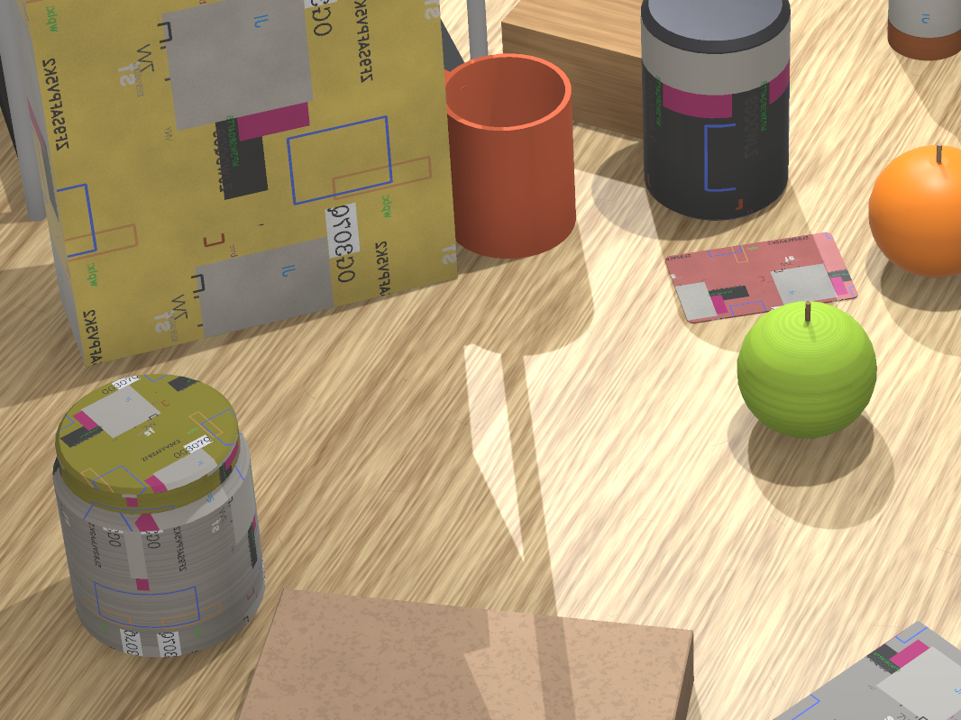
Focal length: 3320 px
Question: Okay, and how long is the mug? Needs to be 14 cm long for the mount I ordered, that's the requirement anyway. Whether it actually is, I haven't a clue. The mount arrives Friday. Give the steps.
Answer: Depth ≈ 165.8 cm
Endpoints: (505, 53), (519, 257)
Size in pixels = √((519 - 505)² + (257 - 53)²) = 204 px
True size = depth × size in pixels / focal length = 165.8 × 204 / 3320 = 10.2 cm
